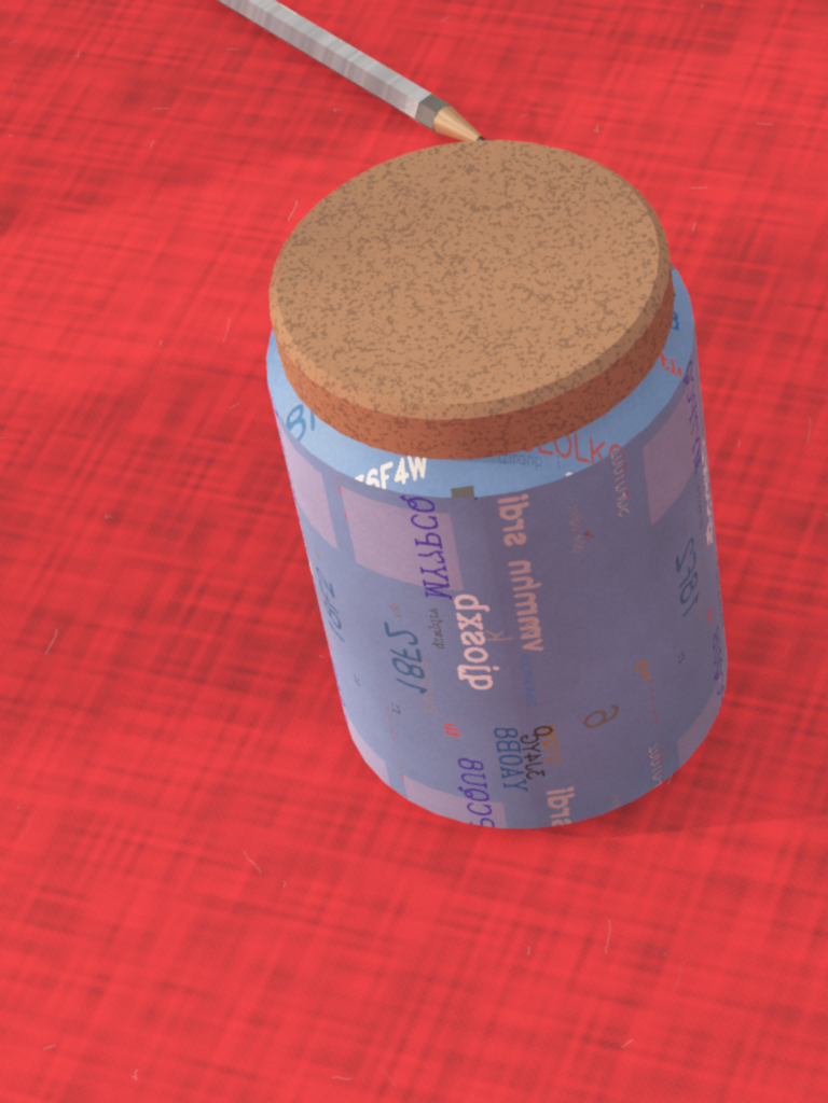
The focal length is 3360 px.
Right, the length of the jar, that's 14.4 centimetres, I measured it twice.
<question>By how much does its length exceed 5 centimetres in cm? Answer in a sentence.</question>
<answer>Going by the figure you gave, it's 9.4 centimetres.</answer>
